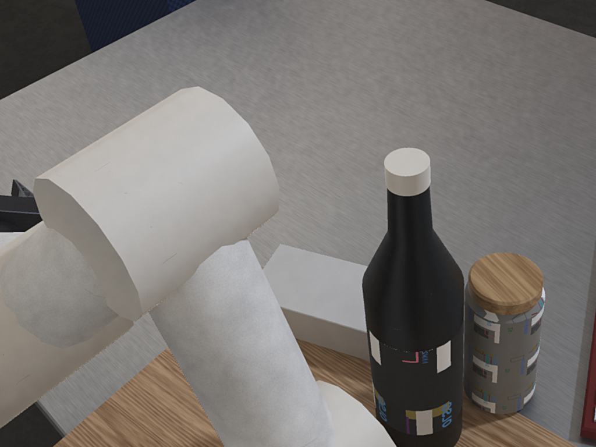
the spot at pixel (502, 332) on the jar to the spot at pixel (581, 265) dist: 24.4 cm.
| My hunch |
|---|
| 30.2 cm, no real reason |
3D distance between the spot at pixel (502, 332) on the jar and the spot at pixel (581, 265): 24.4 cm.
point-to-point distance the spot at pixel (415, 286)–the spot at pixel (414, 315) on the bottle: 2.3 cm.
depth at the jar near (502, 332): 65.5 cm.
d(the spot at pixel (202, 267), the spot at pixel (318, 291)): 35.4 cm.
